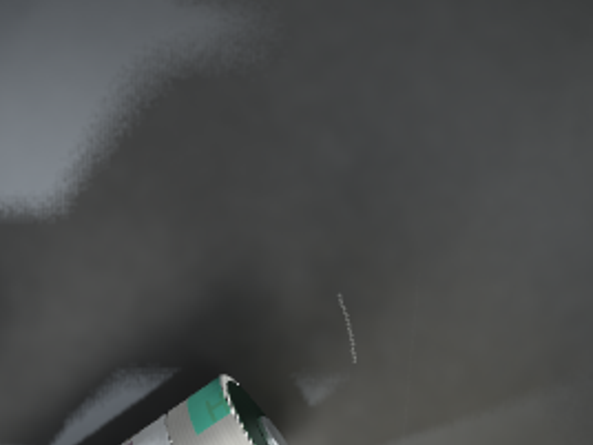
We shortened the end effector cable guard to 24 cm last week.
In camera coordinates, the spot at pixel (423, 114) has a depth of 11.2 cm.
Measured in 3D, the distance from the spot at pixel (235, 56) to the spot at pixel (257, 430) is 5.4 cm.
